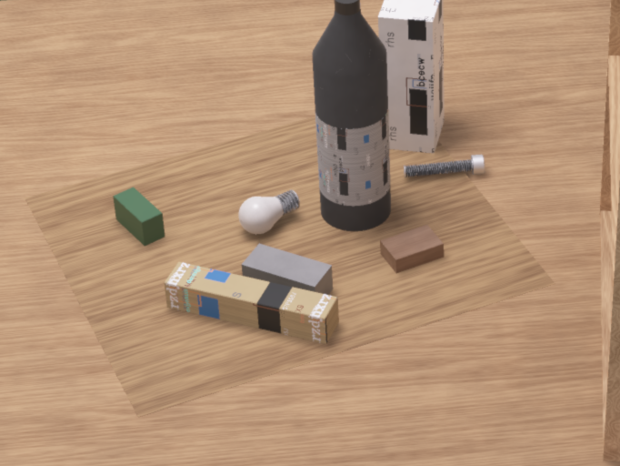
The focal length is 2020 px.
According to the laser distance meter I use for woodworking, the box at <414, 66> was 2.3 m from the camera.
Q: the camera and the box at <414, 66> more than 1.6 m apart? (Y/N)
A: Y
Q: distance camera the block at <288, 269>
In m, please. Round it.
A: about 2.2 m
